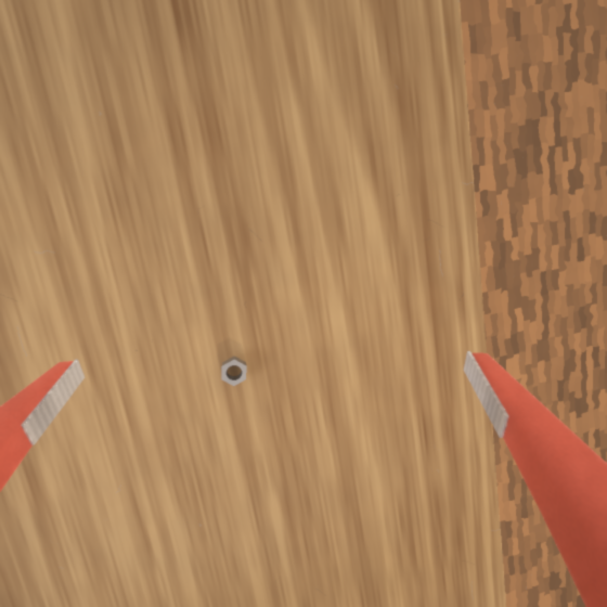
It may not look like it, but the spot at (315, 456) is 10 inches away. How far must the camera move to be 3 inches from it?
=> 7 inches
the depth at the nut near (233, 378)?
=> About 9 inches
